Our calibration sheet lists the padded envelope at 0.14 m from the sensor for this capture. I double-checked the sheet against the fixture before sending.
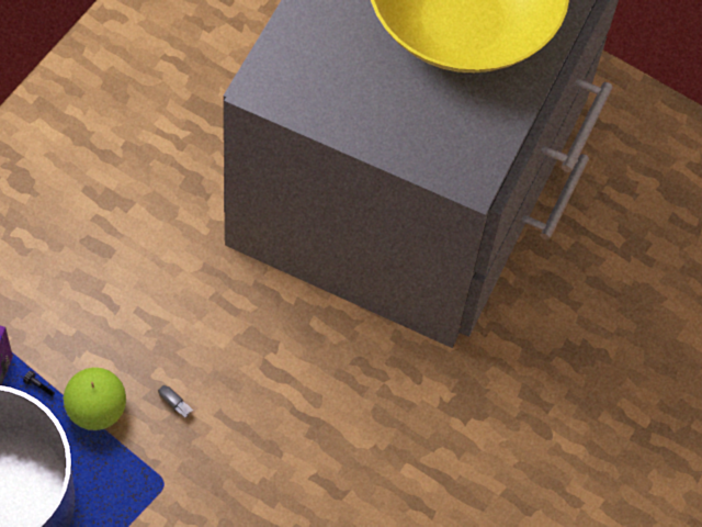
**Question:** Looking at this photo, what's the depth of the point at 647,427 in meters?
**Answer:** 1.93

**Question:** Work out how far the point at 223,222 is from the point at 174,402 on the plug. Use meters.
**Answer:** 0.22

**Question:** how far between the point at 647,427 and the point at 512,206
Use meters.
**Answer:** 0.3

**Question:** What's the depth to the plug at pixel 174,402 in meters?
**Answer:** 1.9

